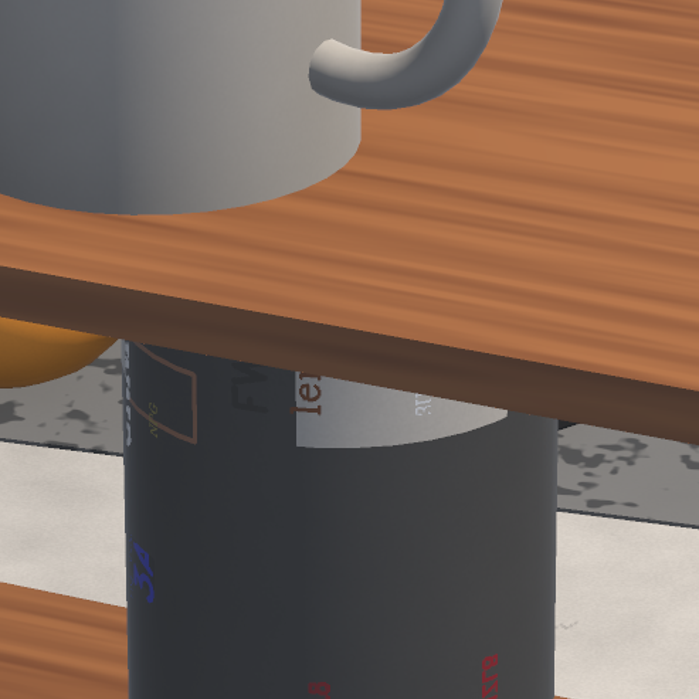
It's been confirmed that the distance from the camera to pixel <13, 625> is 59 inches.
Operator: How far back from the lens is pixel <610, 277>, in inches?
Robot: 46.6 inches
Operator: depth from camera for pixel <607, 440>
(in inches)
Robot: 64.4 inches
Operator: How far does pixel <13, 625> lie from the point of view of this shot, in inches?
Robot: 59 inches
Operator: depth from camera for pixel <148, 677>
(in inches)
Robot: 53 inches
